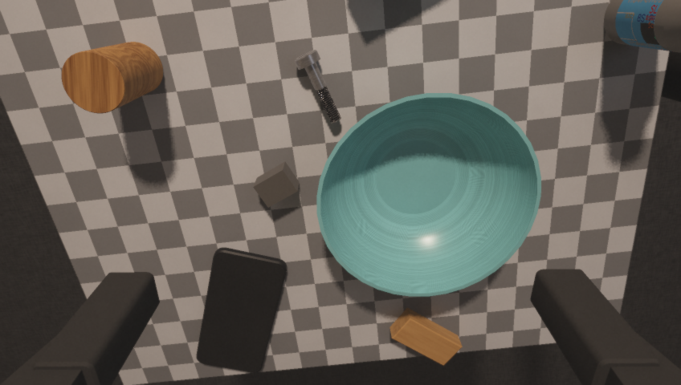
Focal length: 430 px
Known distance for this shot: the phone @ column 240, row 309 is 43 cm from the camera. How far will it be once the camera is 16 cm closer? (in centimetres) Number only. 27
